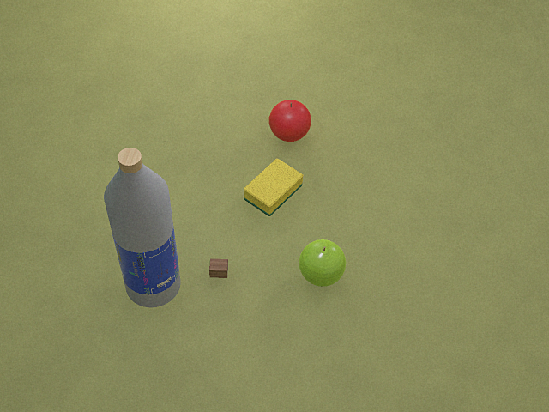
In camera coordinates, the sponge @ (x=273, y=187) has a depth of 131.7 cm.
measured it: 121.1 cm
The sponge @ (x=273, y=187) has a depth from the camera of 121.1 cm.
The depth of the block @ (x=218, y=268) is 112.6 cm.
